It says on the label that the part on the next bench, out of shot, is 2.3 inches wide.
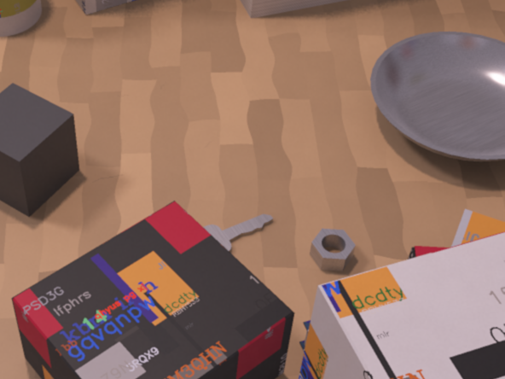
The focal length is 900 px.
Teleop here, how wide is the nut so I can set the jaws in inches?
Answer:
approximately 0.8 inches
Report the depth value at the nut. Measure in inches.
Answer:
approximately 18.4 inches
